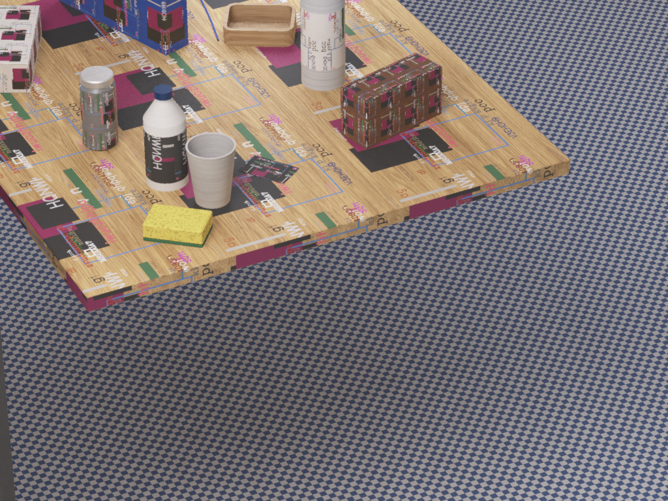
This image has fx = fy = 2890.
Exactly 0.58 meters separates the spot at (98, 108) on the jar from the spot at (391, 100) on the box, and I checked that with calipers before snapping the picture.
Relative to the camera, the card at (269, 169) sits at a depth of 5.71 meters.
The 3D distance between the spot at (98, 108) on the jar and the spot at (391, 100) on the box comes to 0.58 meters.
